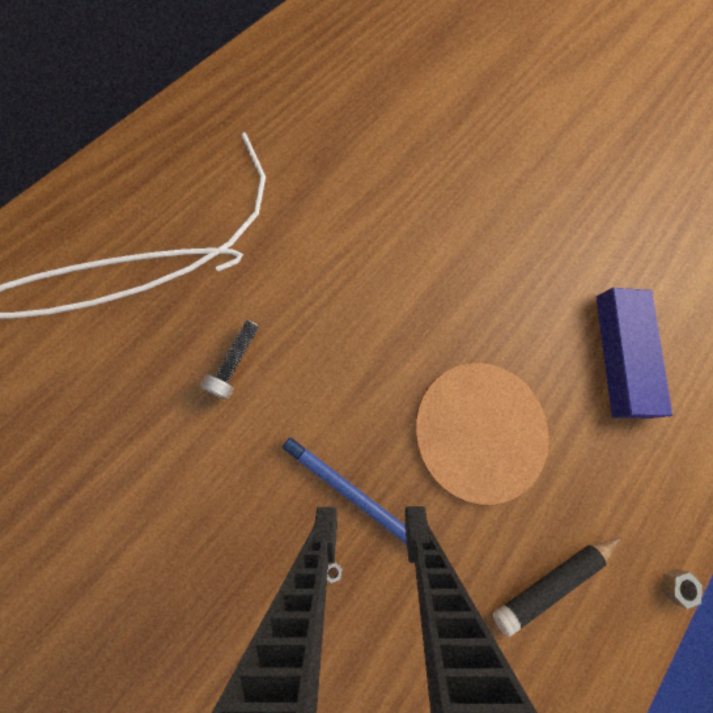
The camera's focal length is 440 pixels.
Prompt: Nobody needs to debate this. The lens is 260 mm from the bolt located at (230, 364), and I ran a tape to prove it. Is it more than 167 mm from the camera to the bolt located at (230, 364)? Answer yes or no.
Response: Yes.

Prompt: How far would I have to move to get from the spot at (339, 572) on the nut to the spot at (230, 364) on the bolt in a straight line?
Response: 135 mm.

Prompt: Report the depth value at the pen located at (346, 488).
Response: 258 mm.

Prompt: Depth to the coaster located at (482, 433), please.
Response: 283 mm.

